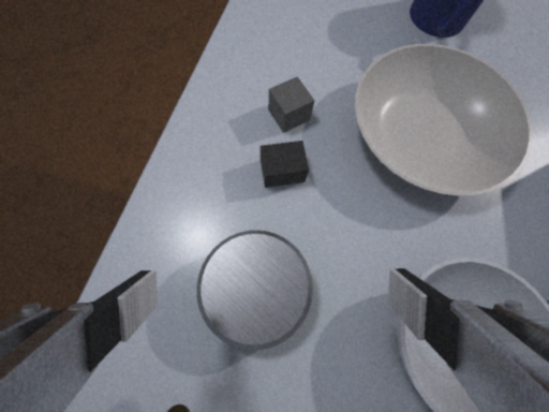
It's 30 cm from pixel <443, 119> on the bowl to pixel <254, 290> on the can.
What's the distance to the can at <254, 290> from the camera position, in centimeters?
24.7

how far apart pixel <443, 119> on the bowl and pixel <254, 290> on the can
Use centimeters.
30

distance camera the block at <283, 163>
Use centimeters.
29.6

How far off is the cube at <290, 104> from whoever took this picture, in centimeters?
31.3

